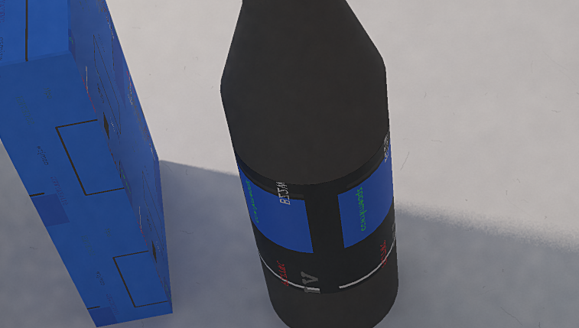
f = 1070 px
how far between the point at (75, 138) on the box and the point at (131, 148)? 67 mm
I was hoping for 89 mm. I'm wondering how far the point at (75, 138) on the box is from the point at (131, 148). 67 mm
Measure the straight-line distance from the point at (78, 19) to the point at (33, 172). 61 mm
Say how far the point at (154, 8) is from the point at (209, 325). 216 mm
